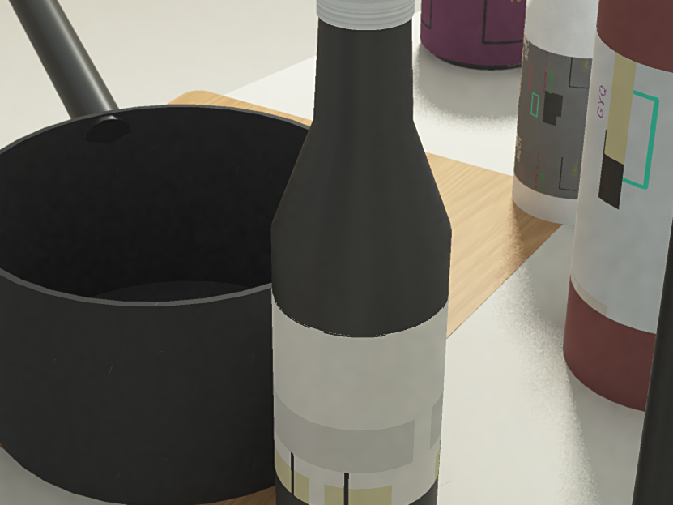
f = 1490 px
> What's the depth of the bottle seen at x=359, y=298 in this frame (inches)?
19 inches
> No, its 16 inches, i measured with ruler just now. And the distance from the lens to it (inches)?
16 inches
